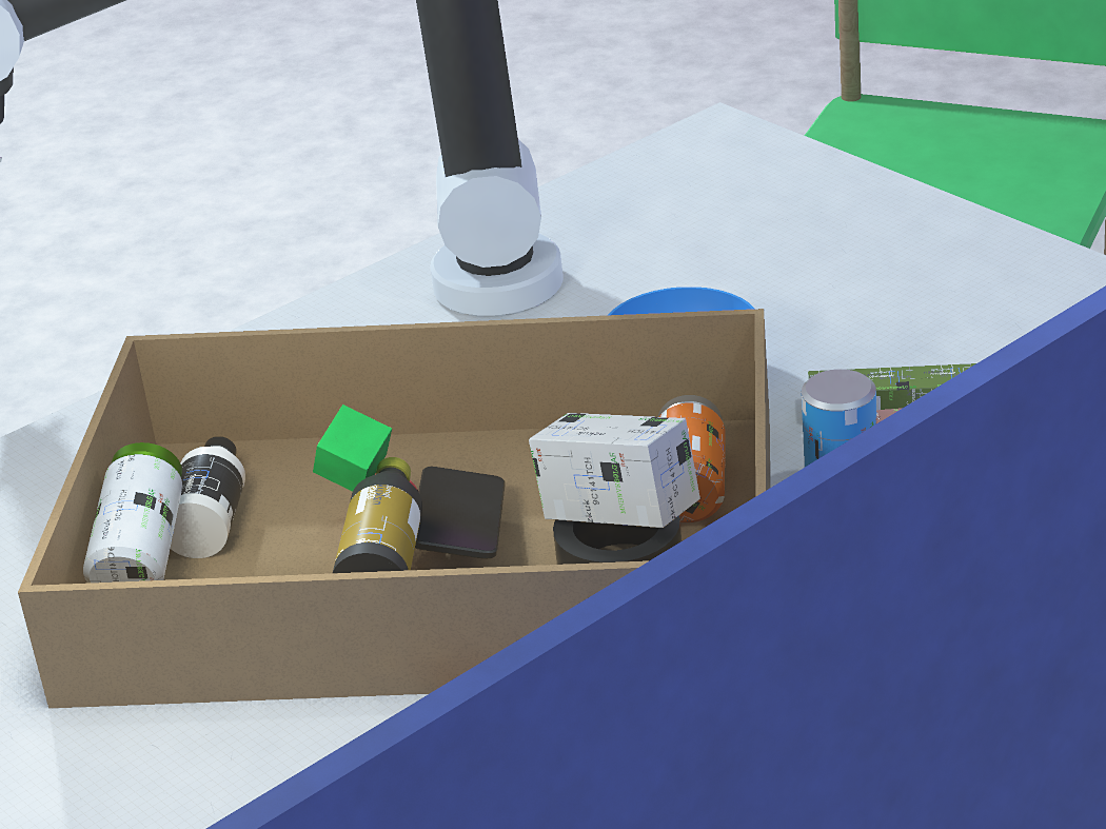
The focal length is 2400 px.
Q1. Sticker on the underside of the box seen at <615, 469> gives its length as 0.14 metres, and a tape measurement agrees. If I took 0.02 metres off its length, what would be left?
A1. 0.12 metres.

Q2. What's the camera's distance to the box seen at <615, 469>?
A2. 2.03 metres.

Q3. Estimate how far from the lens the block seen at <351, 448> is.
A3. 2.07 metres.

